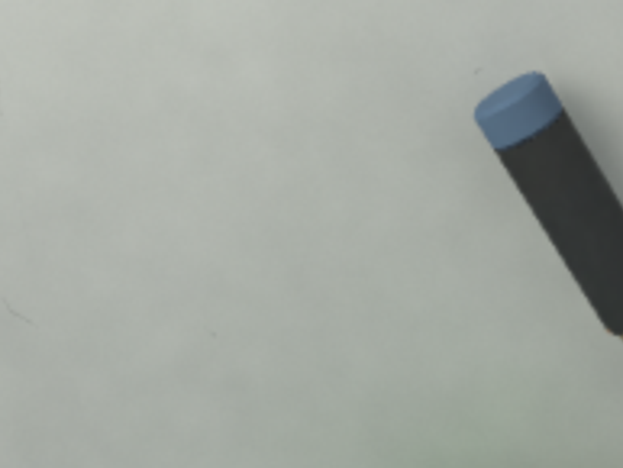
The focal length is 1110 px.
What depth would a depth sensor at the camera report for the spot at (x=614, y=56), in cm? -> 20.4 cm
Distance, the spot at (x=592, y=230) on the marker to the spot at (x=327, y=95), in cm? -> 5.7 cm
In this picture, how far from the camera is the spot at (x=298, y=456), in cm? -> 24 cm
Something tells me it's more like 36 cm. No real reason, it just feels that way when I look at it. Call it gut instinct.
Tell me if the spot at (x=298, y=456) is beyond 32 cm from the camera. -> no
